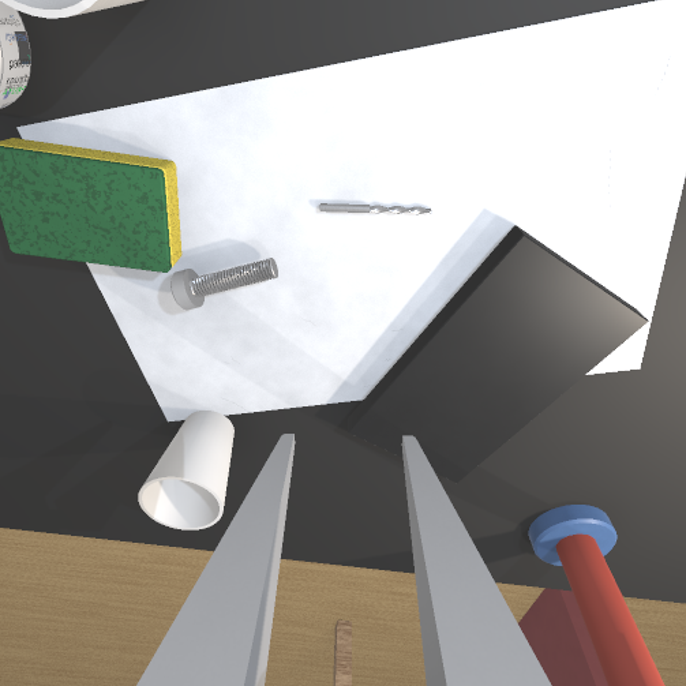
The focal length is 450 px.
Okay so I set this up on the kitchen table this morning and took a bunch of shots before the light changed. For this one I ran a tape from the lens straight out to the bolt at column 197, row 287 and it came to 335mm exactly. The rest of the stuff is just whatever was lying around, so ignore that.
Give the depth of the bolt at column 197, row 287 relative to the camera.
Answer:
335mm
